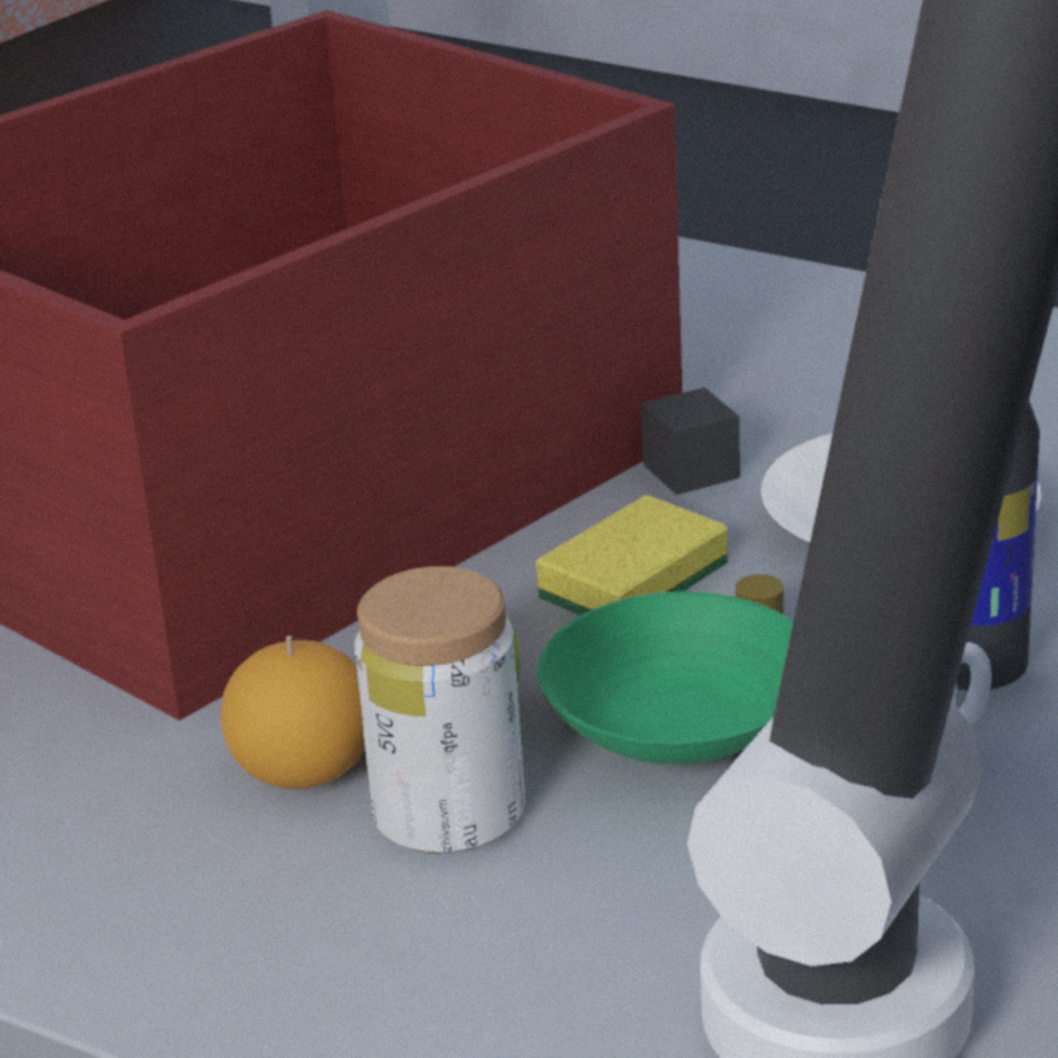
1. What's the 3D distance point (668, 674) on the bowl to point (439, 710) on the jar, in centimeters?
19.7 centimeters.
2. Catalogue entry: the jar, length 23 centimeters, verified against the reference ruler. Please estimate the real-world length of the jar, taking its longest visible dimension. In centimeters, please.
23 centimeters.
